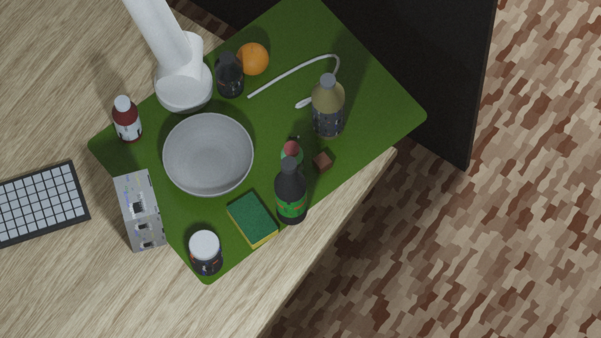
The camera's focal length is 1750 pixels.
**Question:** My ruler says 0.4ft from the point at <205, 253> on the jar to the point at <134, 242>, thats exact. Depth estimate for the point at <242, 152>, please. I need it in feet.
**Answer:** 9.1ft.

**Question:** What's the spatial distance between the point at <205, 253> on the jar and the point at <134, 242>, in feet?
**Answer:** 0.4ft

